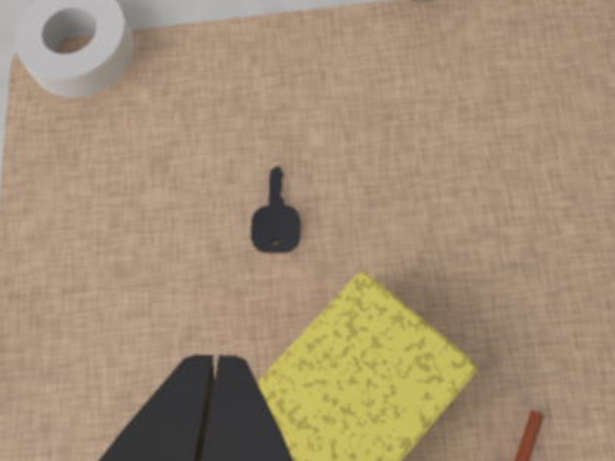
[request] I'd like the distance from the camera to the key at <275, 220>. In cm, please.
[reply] 32.9
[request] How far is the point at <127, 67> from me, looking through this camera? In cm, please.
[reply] 37.3
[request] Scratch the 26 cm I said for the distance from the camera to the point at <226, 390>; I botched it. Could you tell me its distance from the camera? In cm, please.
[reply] 8
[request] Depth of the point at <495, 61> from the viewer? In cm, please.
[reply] 36.1
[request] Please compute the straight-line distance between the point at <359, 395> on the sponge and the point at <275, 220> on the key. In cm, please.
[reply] 10.5
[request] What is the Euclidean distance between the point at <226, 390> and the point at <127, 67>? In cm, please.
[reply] 32.9
